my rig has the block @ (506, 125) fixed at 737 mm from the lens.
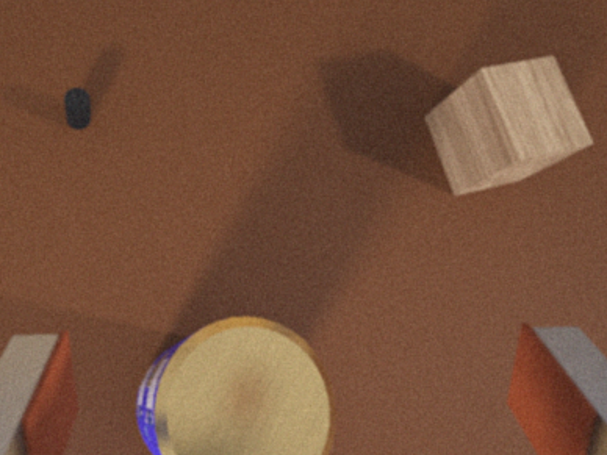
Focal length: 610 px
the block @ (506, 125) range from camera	737 mm
